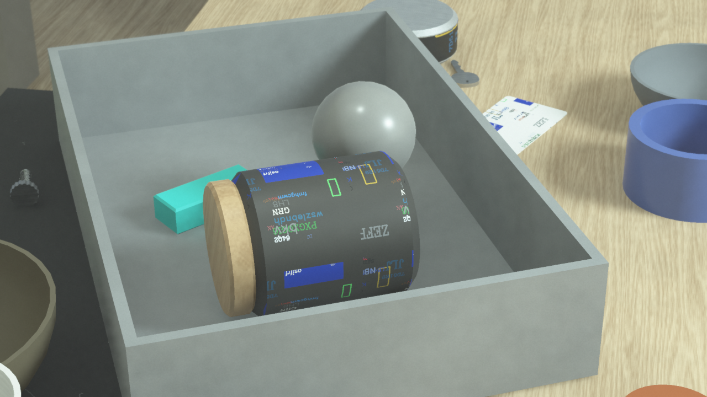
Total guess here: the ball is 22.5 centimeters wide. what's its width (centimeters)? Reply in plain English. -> I'd say 6.4 centimeters.
